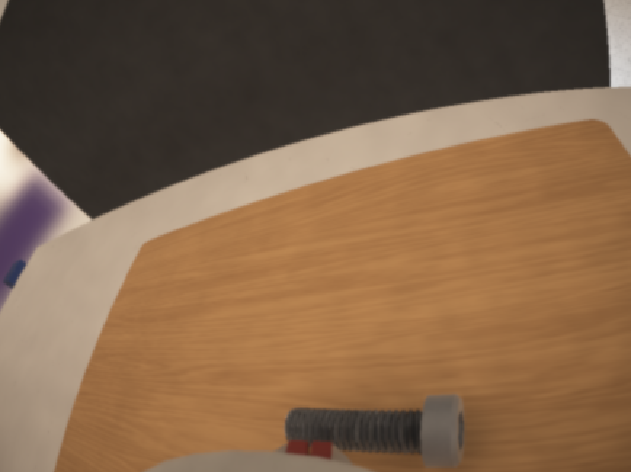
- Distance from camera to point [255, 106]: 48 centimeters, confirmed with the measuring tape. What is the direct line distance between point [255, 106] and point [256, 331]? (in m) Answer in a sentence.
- It comes to 0.39 metres.
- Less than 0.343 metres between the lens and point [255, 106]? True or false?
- false
